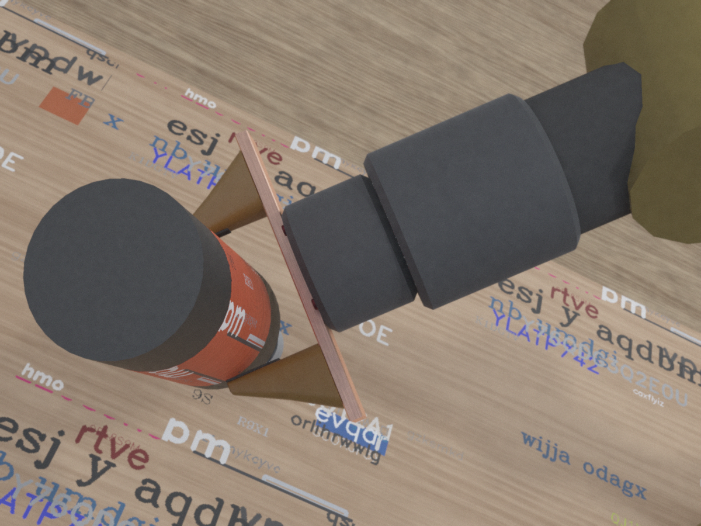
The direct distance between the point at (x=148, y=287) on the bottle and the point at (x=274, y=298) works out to 13.3 cm.
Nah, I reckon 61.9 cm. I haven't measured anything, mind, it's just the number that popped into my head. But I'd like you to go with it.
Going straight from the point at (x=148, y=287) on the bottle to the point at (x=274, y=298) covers 13.3 cm.
